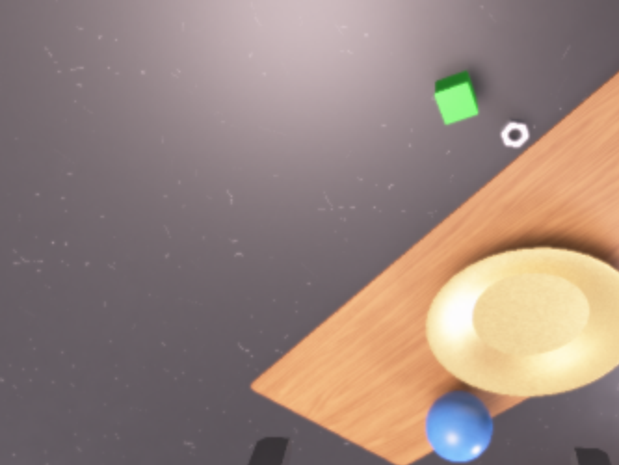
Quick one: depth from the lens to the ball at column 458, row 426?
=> 48.3 cm
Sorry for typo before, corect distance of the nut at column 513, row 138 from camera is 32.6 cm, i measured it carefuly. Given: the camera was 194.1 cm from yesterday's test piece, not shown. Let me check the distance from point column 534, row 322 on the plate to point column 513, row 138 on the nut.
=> 16.8 cm
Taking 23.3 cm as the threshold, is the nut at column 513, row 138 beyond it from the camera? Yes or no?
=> yes
